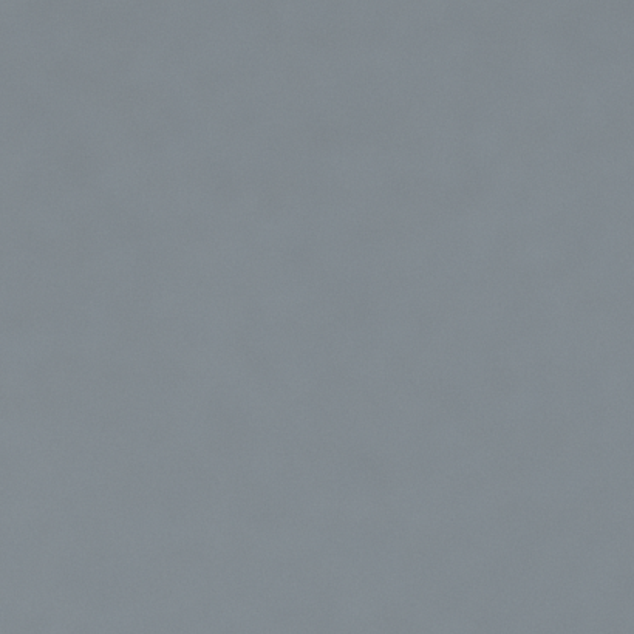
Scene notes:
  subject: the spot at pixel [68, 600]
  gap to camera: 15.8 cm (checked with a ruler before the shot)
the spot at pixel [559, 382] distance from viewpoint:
15.3 cm
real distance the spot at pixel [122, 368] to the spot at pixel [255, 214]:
1.4 cm
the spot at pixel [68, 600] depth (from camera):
15.8 cm
